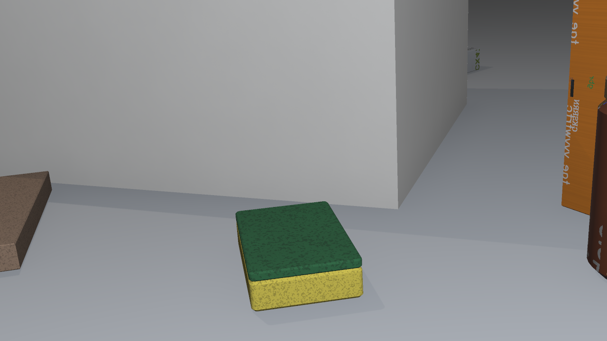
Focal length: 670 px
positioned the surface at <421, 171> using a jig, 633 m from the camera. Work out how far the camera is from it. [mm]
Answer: It looks closer to 633 mm, so I'd double-check that 633 m.
